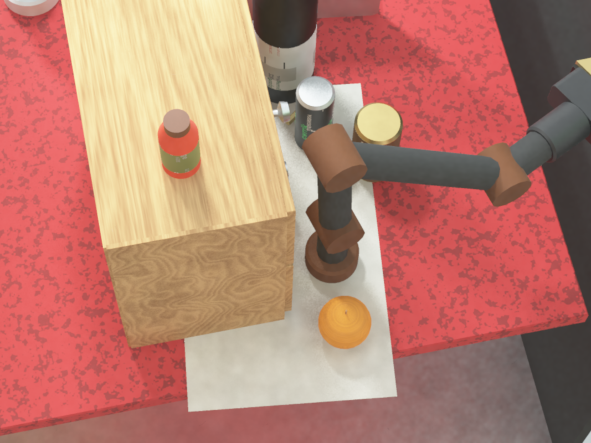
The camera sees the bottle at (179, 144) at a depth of 1.63 m.
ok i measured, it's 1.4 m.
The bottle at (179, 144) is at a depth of 1.4 m.
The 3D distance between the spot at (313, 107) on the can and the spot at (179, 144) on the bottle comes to 0.33 m.
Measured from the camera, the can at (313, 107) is 1.69 m away.
